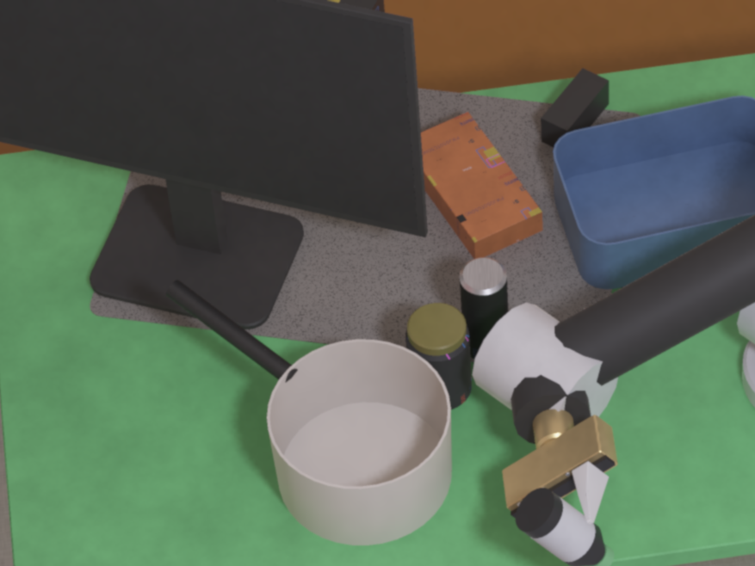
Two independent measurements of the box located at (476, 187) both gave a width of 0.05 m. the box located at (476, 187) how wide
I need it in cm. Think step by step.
Actual size = 5.0 cm (given)
There's nothing to calculate: the width is 5.0 cm.
